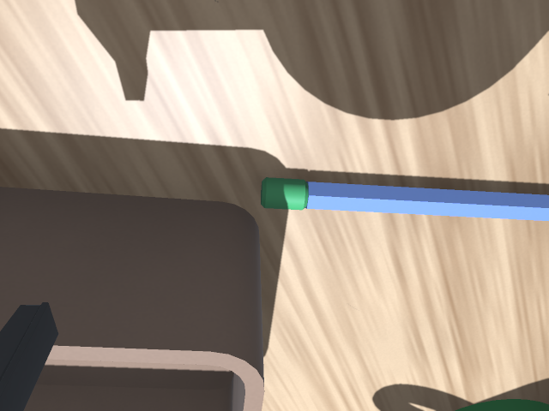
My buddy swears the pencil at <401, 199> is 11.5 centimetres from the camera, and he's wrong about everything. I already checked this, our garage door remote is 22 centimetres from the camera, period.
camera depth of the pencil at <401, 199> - 13.6 centimetres.
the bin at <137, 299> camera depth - 10.7 centimetres.
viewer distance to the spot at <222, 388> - 18.4 centimetres.
